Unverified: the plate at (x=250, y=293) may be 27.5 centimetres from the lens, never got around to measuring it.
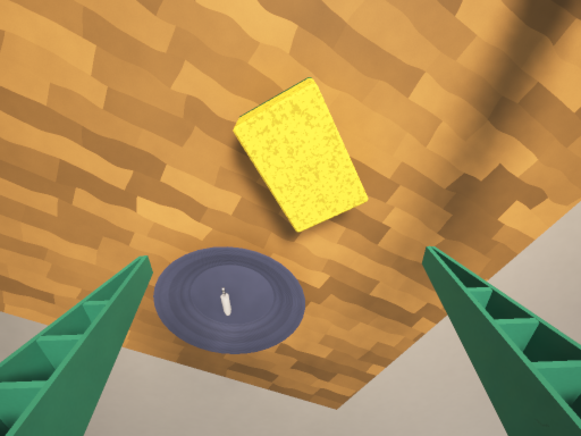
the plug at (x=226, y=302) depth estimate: 37.9 centimetres
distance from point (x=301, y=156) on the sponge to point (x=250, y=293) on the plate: 20.1 centimetres
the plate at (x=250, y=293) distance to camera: 38.5 centimetres
